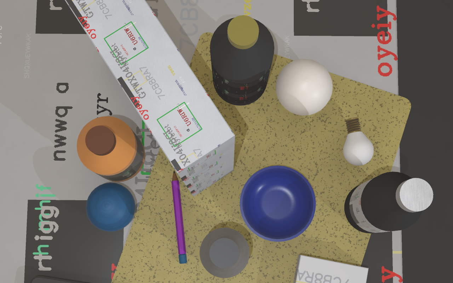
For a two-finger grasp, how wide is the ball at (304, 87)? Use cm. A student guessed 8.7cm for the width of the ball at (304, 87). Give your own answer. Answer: 6.5 cm
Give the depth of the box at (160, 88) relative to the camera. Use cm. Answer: 63.2 cm
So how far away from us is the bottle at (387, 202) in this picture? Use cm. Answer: 72.8 cm
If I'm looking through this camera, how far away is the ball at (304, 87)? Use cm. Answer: 86 cm
